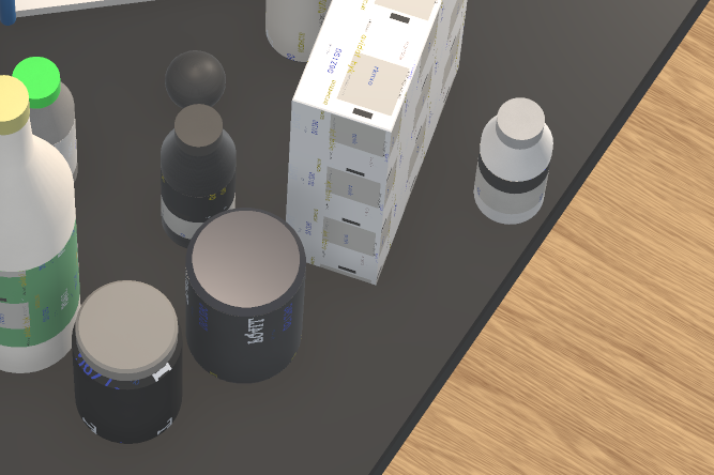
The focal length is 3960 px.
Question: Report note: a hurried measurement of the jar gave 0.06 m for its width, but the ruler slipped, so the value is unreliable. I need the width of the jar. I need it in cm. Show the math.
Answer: Depth ≈ 241.7 cm
Edge pixels: (73, 362), (181, 362)
Apparent size = 181 − 73 = 108 px
Physical size = depth × apparent size / focal length = 241.7 × 108 / 3960 = 6.6 cm
